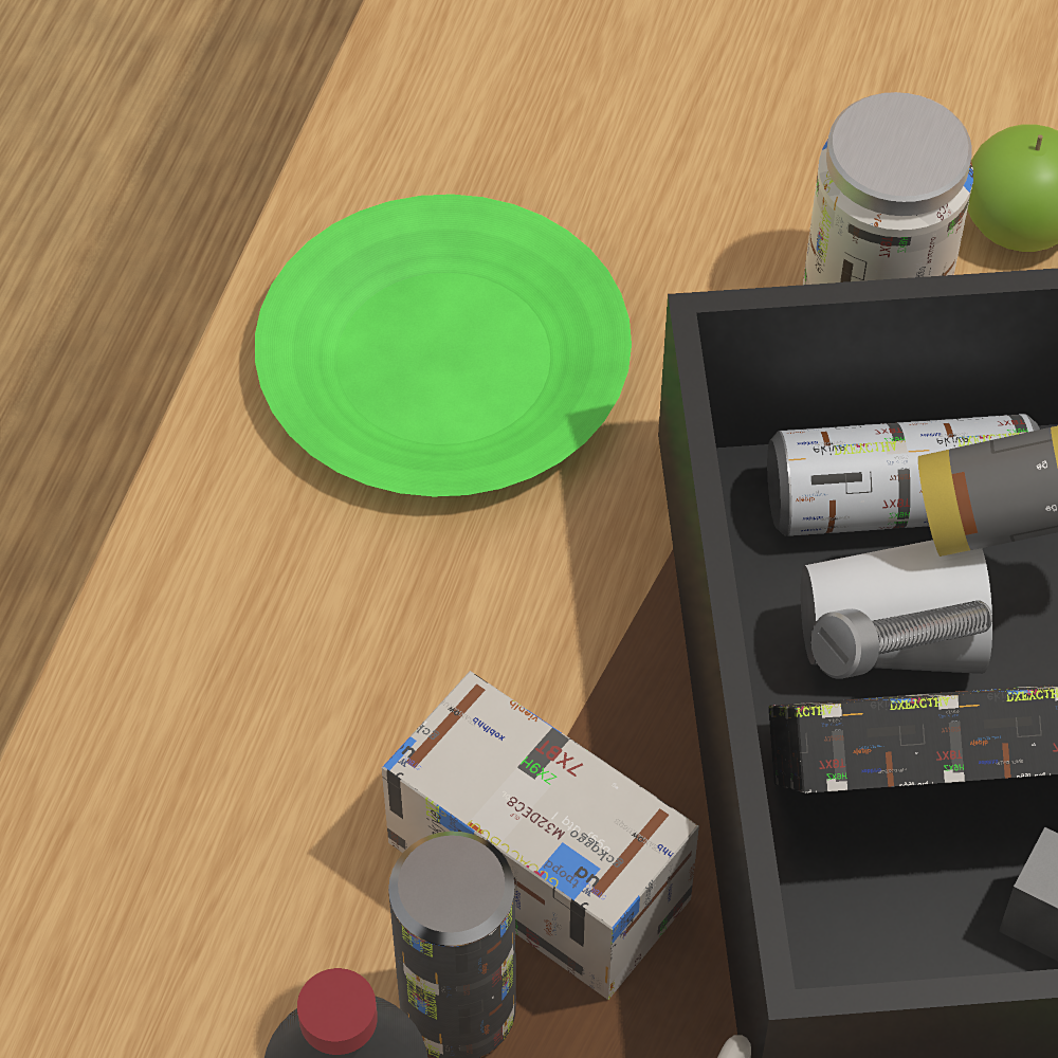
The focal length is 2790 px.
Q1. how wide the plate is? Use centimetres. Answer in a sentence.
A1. The span of the plate from edge to edge is 19.8 centimeters.

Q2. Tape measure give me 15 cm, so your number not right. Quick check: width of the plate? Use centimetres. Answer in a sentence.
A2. Width-wise, the plate comes in at 15 centimeters.

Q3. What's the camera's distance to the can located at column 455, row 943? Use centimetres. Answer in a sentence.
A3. The can located at column 455, row 943 has a depth from the camera of 87.9 centimeters.

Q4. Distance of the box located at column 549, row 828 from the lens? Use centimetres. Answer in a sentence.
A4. The camera is separated from the box located at column 549, row 828 by 94.6 centimeters.

